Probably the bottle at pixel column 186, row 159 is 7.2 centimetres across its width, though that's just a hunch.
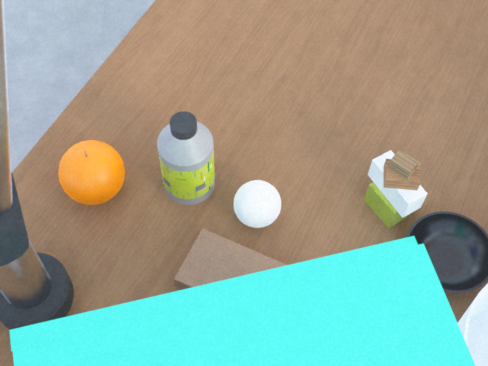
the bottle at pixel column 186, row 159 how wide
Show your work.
Depth ≈ 80.9 cm
Opposite edges: (160, 161), (213, 154)
Apparent span = √((213 - 160)² + (161 - 154)²) = 53 px
Focal length ≈ 710 px
Physical span = depth · apparent span / focal length = 80.9 · 53 / 710 = 6.0 cm
